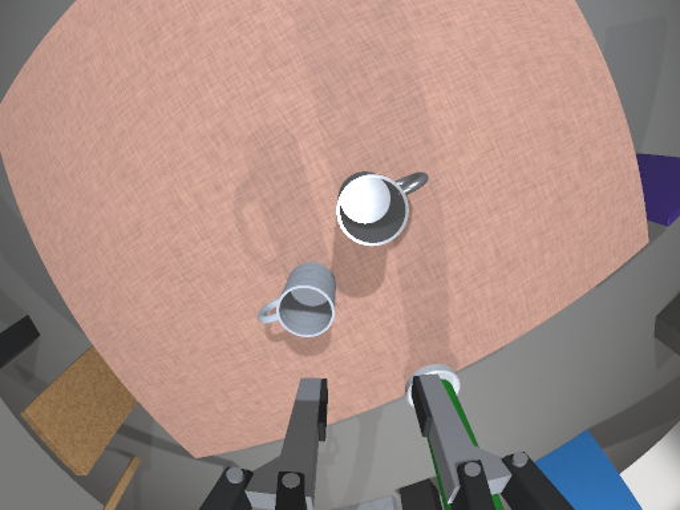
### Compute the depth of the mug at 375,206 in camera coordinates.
The camera sees the mug at 375,206 at a depth of 381mm.

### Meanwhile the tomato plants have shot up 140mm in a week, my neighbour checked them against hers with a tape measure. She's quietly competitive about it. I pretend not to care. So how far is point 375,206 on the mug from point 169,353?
Point 375,206 on the mug and point 169,353 are 412mm apart.

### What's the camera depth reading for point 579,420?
Point 579,420 has a depth from the camera of 1621mm.

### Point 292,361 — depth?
The camera is separated from point 292,361 by 454mm.

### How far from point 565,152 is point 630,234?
The segment joining point 630,234 and point 565,152 has a length of 229mm.

